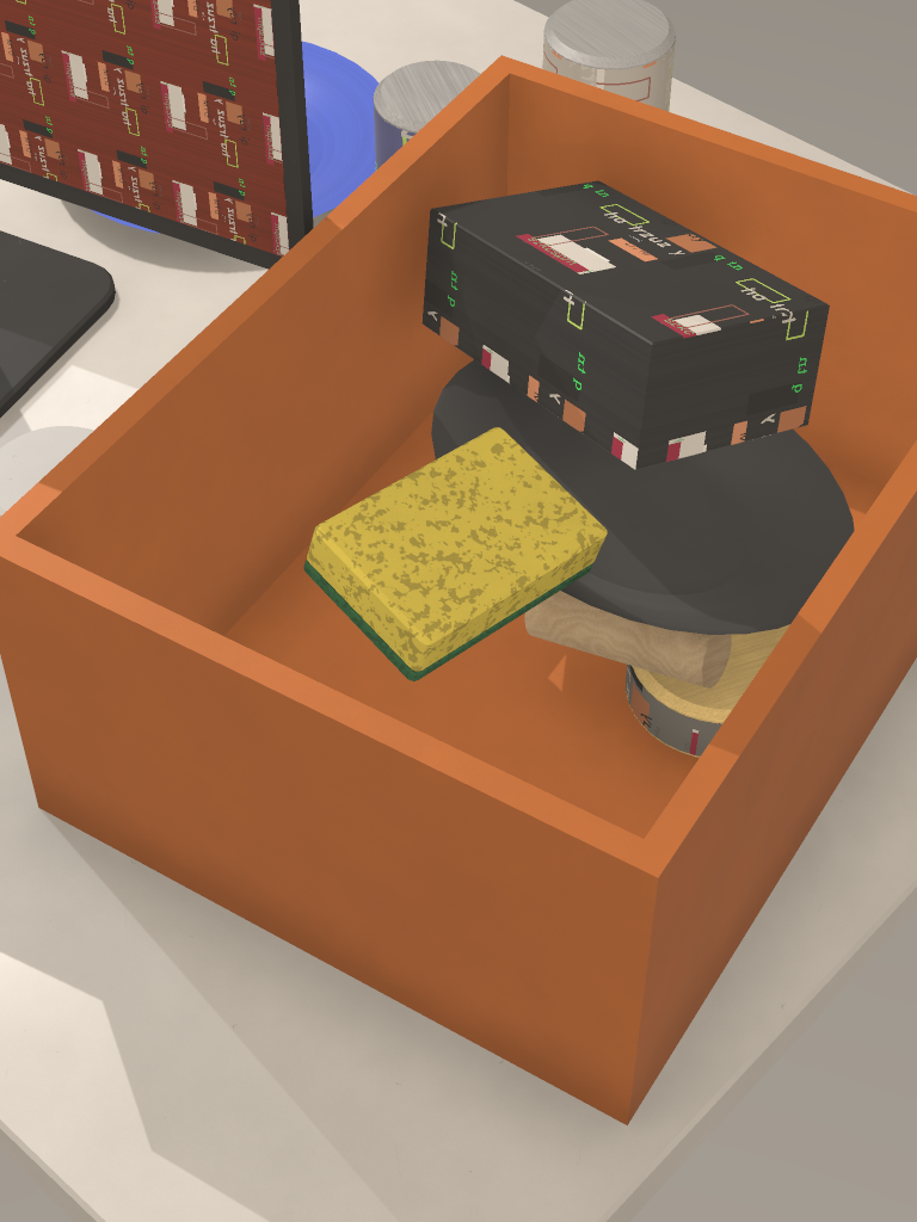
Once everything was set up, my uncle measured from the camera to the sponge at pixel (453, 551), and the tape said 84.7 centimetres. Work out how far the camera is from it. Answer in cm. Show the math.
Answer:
Depth = 84.7 cm, as given
There's nothing to calculate: the depth is 84.7 cm.
